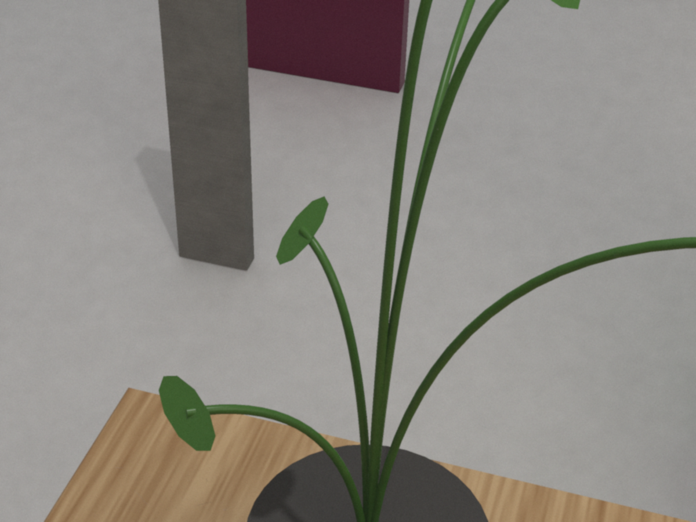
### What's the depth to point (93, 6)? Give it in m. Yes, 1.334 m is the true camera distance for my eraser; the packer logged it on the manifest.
2.897 m

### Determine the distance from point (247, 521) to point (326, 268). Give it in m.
0.143 m

